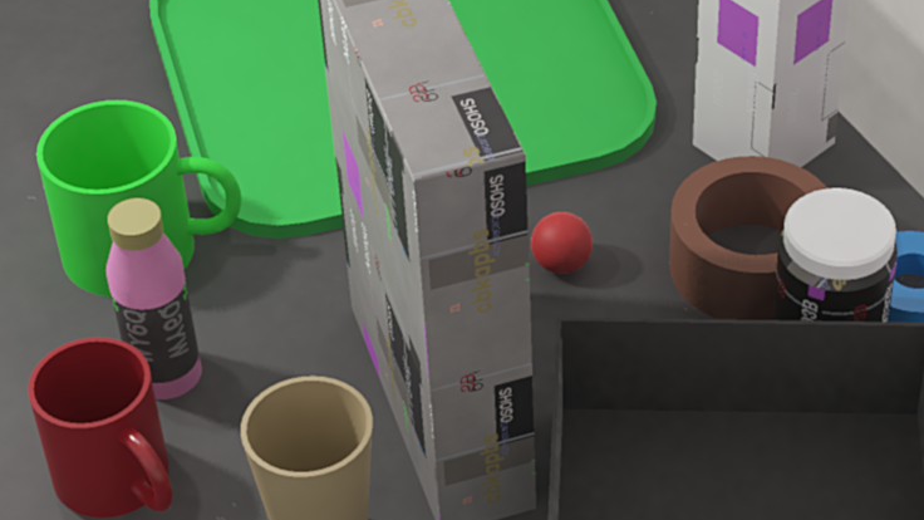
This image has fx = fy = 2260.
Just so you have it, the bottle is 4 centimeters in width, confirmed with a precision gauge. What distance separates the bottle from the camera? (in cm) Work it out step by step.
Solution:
True size: about 4.0 cm (as stated)
Opposite edges: (113, 306), (187, 291)
Size in the image = sqrt((187 - 113)^2 + (306 - 291)^2) = 76 px
Depth = focal length * true size / size in the image = 2260 * 4.0 / 76 = 118.9 cm
